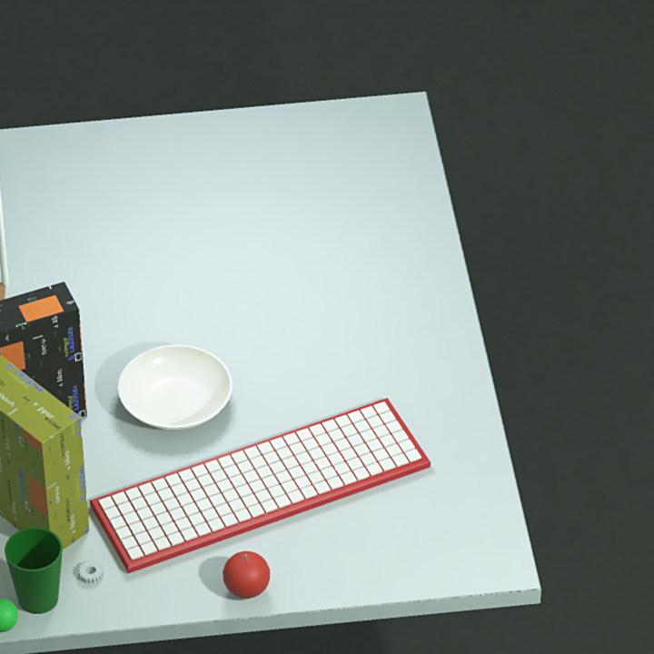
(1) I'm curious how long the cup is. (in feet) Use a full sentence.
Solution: The longest visible dimension of the cup is 0.4 ft.
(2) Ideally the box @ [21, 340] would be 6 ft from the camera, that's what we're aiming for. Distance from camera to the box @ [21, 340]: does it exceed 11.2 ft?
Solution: Yes.
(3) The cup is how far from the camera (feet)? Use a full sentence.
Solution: The z-distance from the camera to the cup is 13.9 ft.
